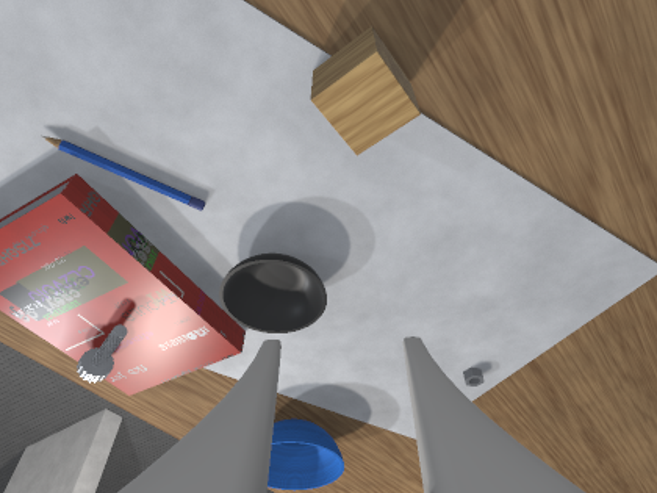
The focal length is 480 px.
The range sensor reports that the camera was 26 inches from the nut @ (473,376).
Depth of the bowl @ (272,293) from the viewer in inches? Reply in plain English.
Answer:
The bowl @ (272,293) is at a depth of 22.3 inches.
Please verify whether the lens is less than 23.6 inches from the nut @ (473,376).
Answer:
No.
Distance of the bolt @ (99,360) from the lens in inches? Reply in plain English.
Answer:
Measured from the camera, the bolt @ (99,360) is 22.2 inches away.
